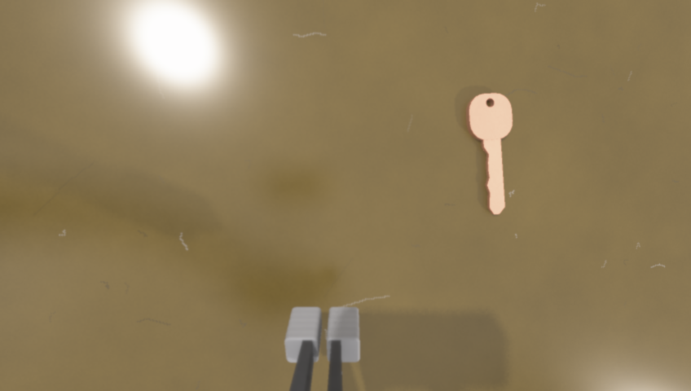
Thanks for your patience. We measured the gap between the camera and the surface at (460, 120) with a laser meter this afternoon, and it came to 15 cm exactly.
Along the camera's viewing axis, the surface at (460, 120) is 15 cm out.
